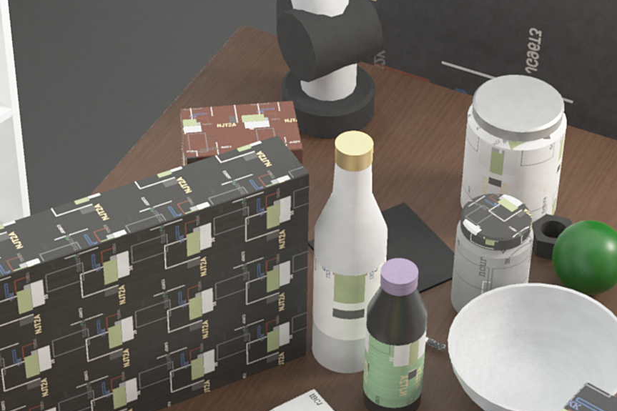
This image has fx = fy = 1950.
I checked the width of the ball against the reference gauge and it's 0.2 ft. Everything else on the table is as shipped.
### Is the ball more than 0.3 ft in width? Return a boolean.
False

